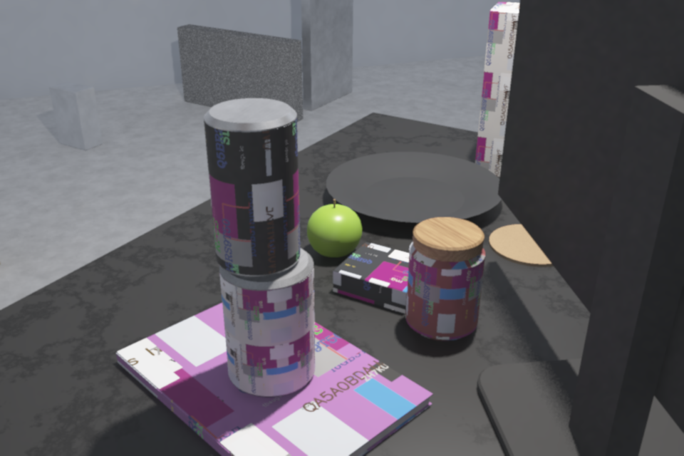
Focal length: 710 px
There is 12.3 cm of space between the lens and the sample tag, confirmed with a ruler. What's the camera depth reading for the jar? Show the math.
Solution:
Physical size ~ 11.4 cm
Endpoints: (442, 339), (449, 217)
Size in the image = sqrt((449 - 442)**2 + (339 - 217)**2) = 122 px
Depth = focal length * physical size / size in the image = 710 * 11.4 / 122 = 66.3 cm
